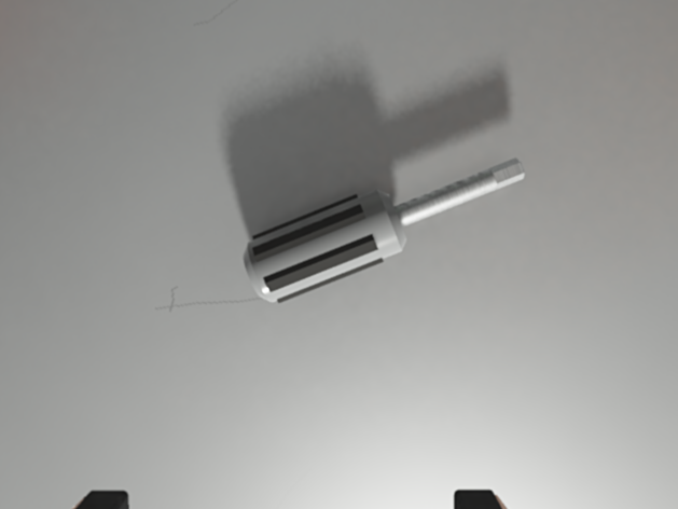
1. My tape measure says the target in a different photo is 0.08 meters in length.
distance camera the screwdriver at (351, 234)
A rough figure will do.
0.21 meters
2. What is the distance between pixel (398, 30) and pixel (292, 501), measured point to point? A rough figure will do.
0.18 meters
